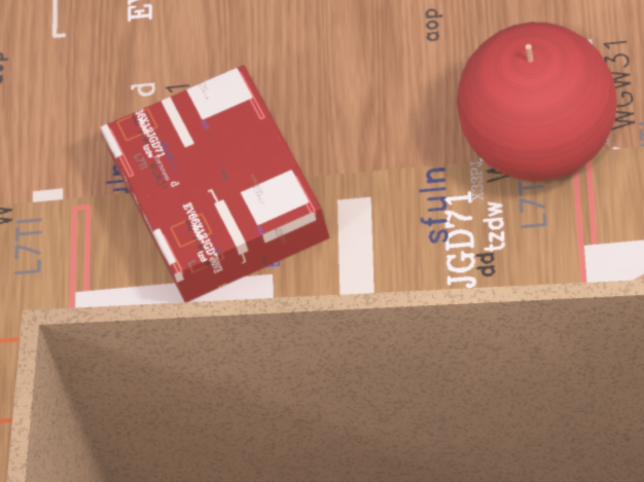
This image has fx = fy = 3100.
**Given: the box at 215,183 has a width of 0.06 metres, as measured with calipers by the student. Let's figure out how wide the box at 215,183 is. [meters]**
0.06 metres

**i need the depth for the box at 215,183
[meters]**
about 1.16 metres

